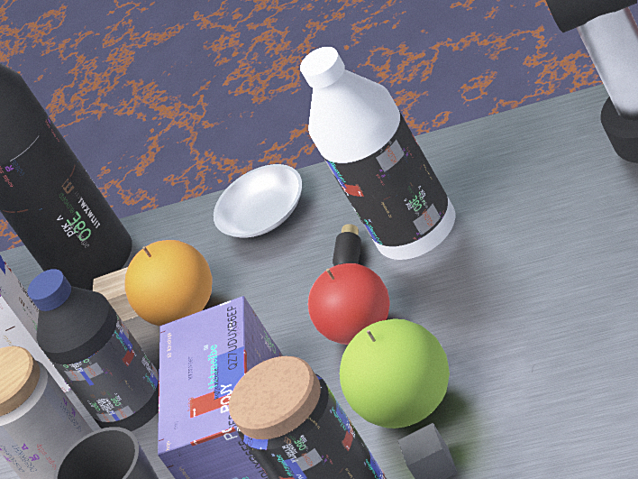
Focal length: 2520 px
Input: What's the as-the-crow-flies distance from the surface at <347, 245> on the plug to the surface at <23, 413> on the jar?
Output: roughly 0.28 m
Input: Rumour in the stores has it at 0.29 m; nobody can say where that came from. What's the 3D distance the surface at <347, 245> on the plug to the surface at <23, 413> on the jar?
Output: roughly 0.28 m
